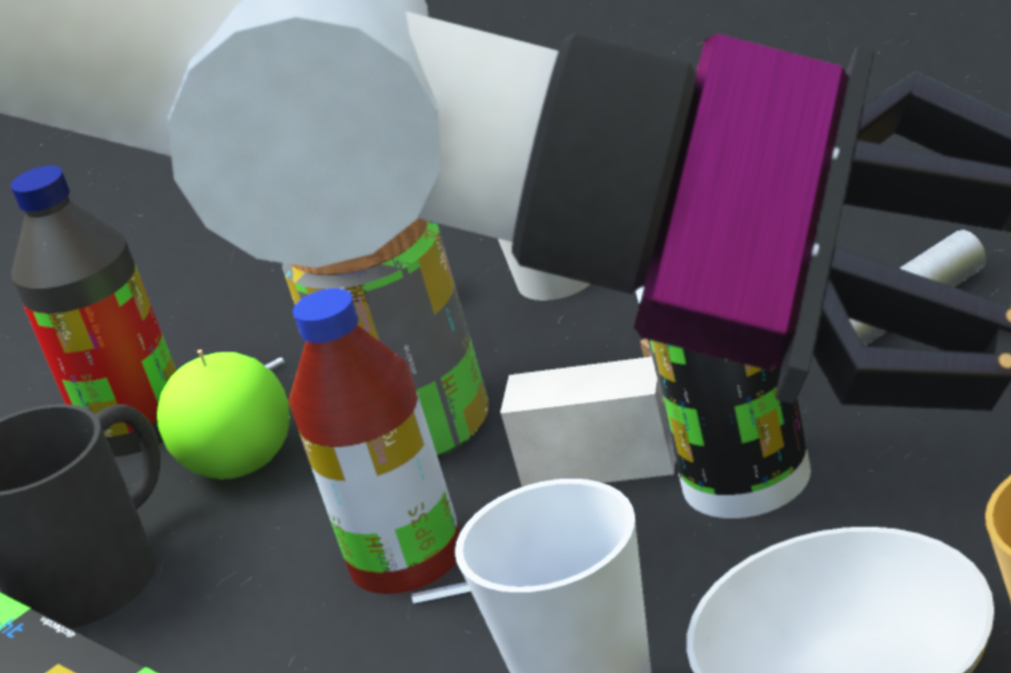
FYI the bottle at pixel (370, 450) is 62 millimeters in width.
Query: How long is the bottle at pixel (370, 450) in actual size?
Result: approx. 168 millimeters
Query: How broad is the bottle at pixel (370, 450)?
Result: 62 millimeters
